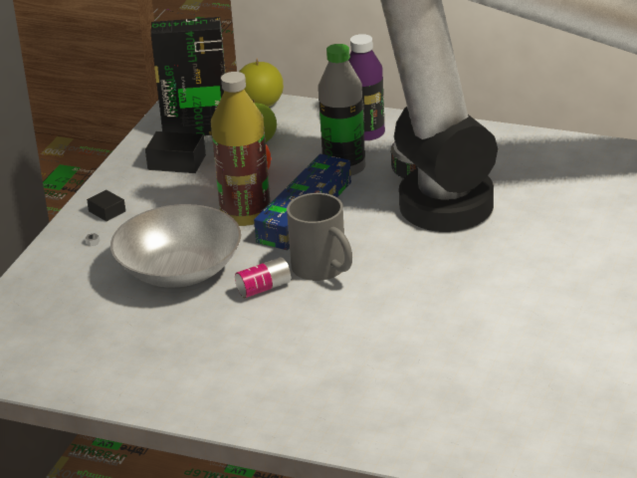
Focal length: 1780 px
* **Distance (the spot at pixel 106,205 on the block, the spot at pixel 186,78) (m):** 0.24
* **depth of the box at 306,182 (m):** 2.32
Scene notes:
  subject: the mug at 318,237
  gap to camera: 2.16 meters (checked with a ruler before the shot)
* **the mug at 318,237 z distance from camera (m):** 2.16
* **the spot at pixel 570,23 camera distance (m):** 2.15
